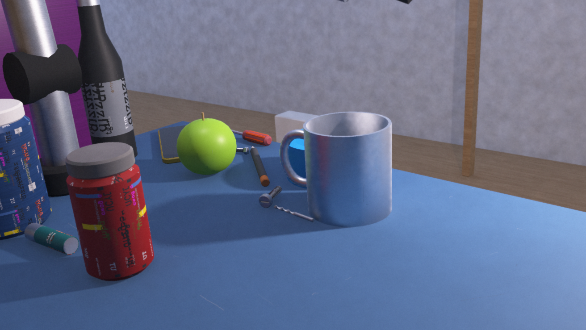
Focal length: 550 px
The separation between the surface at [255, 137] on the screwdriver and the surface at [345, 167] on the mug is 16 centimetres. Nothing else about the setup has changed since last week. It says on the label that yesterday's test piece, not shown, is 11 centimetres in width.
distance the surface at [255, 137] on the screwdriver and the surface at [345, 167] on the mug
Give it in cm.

16 centimetres

